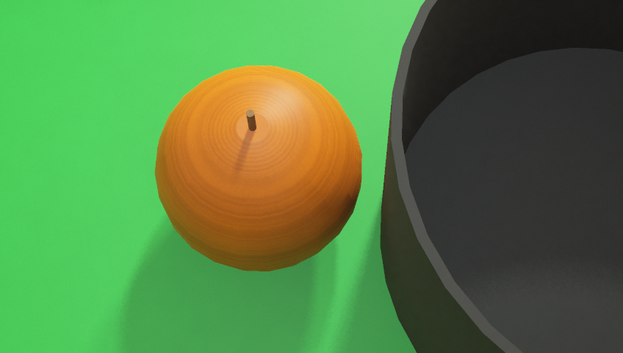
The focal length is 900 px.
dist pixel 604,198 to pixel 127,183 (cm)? 18.1
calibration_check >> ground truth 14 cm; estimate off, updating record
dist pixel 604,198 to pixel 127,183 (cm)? 14
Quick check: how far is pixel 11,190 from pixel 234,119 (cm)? 8.7
